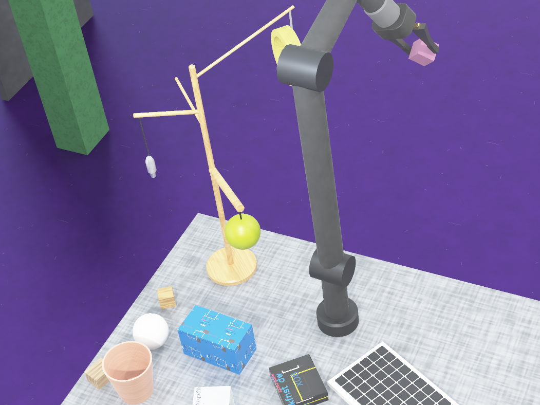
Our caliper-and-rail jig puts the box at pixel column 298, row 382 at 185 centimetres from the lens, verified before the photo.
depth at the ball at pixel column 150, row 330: 193 centimetres
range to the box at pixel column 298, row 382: 185 centimetres
